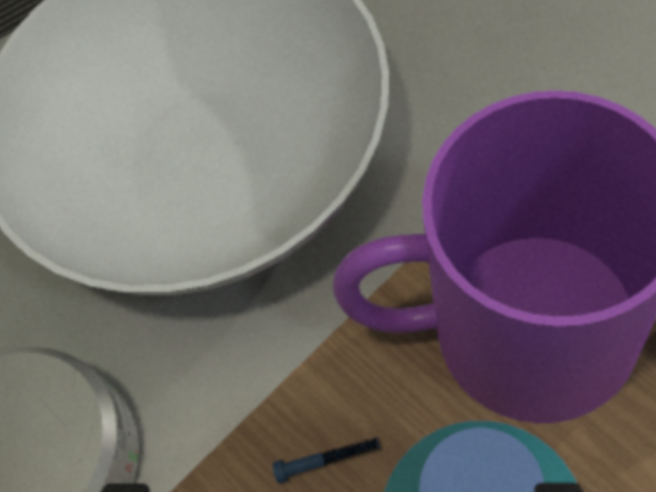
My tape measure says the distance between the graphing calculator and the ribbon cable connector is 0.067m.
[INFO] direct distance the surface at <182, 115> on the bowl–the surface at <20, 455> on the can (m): 0.185
